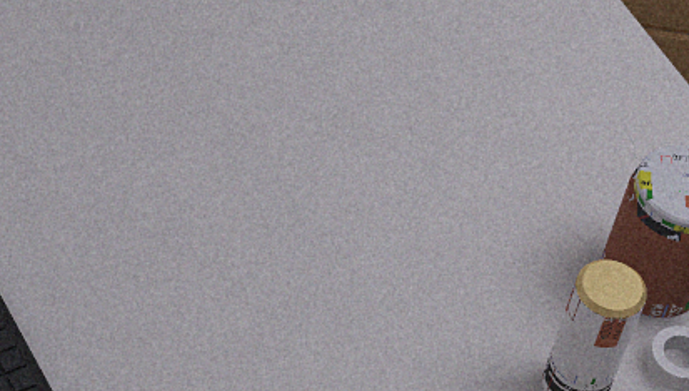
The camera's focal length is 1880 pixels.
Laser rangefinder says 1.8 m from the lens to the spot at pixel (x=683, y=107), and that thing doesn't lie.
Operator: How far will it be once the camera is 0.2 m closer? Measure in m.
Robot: 1.6 m
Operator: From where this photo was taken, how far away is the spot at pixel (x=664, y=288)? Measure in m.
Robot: About 1.59 m
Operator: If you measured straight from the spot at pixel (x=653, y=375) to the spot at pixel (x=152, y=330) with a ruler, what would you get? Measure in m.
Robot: About 0.42 m
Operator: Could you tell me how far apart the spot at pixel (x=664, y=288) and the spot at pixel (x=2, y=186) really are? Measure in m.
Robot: About 0.58 m
